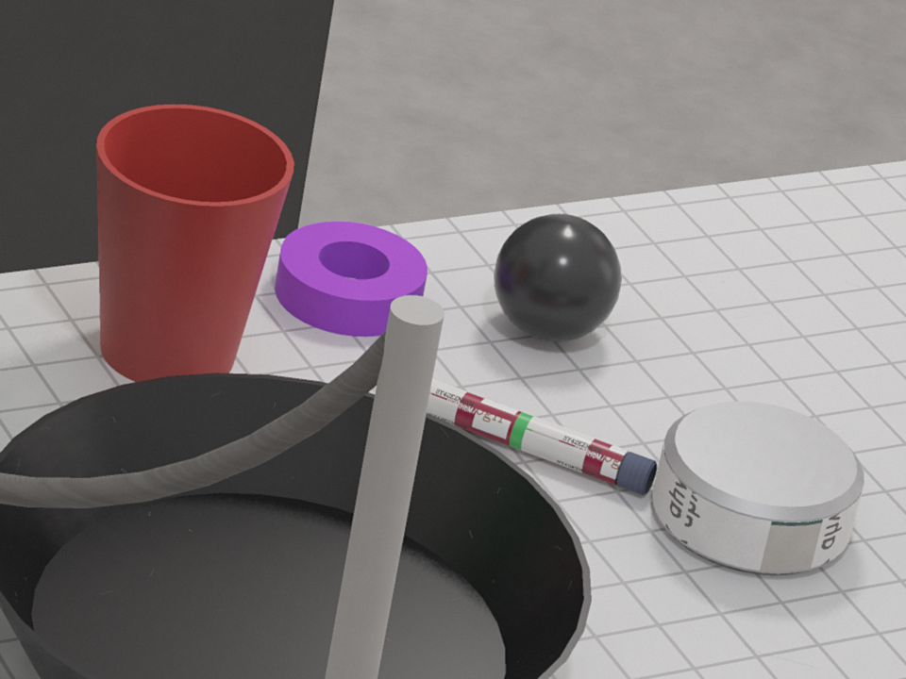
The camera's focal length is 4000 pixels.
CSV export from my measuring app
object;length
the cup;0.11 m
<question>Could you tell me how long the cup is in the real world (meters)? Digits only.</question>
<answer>0.11</answer>
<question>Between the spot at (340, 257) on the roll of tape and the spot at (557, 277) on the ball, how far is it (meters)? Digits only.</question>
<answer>0.1</answer>
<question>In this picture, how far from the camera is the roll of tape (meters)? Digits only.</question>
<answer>1.73</answer>
